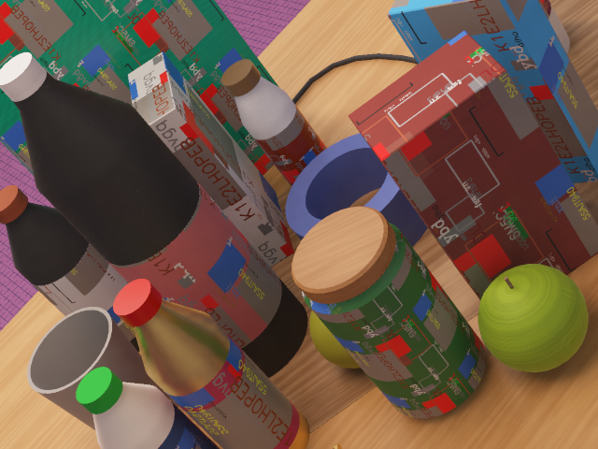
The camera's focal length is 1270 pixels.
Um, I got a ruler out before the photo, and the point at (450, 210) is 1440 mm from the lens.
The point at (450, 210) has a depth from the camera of 1440 mm.
